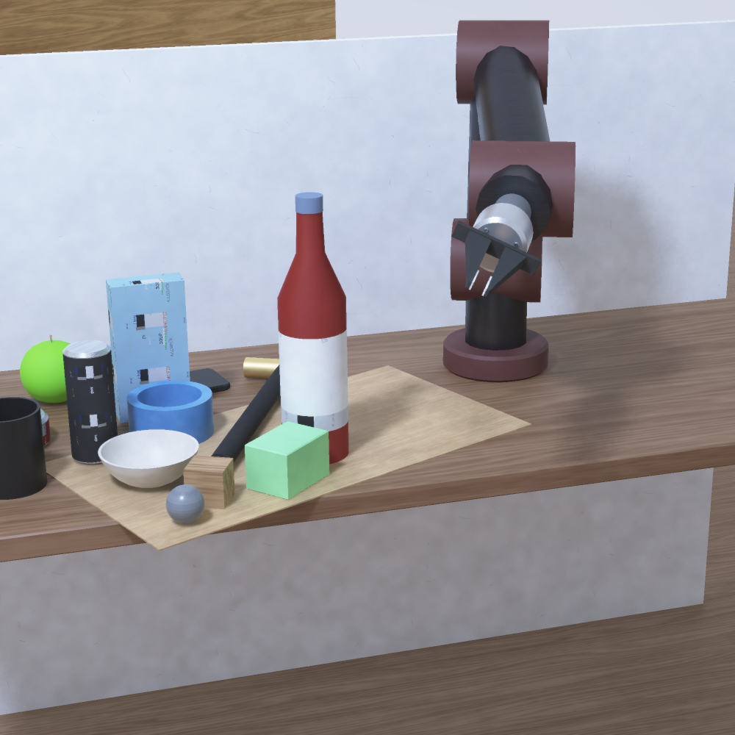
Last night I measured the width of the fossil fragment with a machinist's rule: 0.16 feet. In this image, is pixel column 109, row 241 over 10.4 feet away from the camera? no
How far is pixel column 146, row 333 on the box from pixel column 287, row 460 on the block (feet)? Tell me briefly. Roughly 1 foot in a straight line.
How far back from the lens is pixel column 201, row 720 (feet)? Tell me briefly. 7.4 feet or so.
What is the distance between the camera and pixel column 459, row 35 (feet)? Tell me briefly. Around 6 feet.
